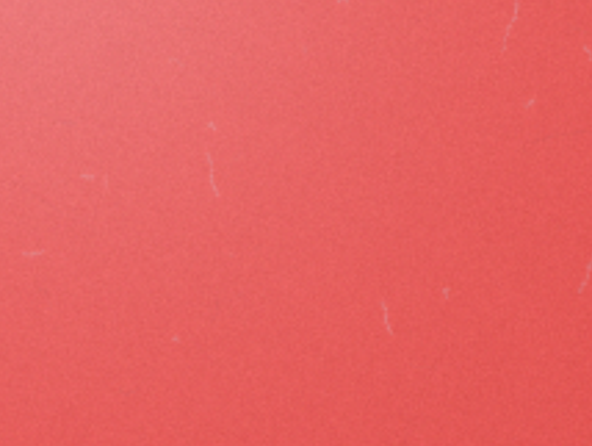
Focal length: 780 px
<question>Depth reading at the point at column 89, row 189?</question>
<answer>~20.4 centimetres</answer>
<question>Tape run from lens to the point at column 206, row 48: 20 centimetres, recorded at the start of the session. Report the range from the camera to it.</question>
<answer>20 centimetres</answer>
